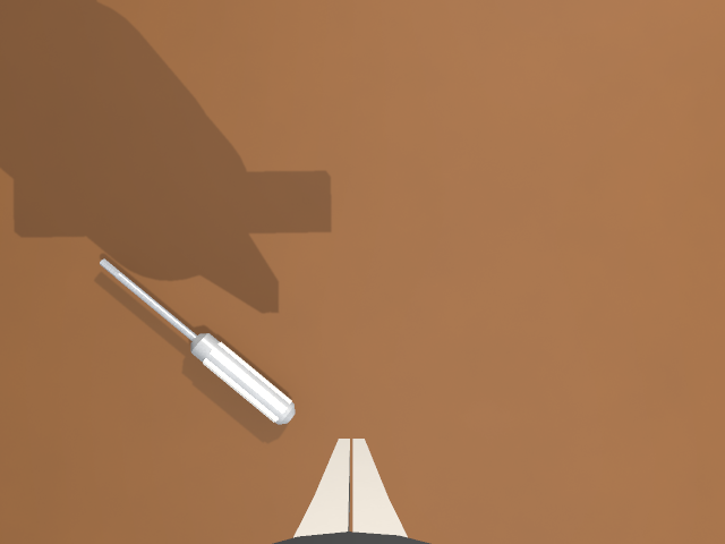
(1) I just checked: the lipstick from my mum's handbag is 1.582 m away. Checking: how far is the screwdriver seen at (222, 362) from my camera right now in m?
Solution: about 0.229 m
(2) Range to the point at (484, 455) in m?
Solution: about 0.249 m
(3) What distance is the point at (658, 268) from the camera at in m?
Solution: about 0.257 m
